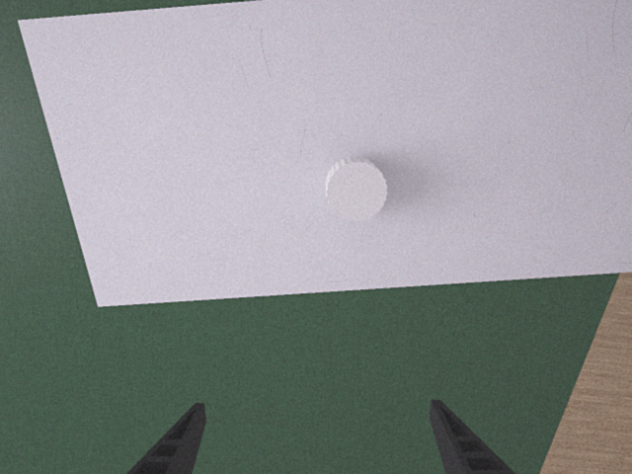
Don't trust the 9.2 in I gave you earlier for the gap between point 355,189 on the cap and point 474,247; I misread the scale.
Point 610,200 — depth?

14 in.

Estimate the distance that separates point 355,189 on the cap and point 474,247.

5.2 in.

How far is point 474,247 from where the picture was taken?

14.5 in.

